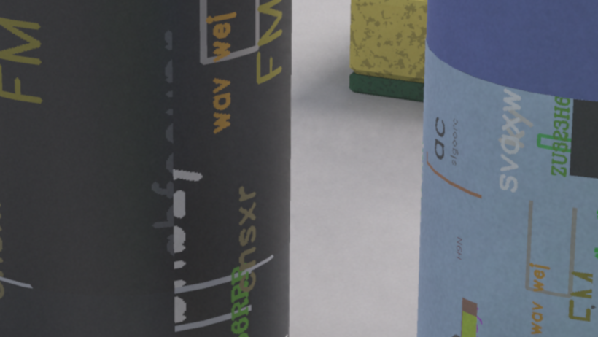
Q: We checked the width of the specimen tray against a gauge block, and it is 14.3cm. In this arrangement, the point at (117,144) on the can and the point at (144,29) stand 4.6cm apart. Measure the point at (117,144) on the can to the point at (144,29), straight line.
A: 4.6cm
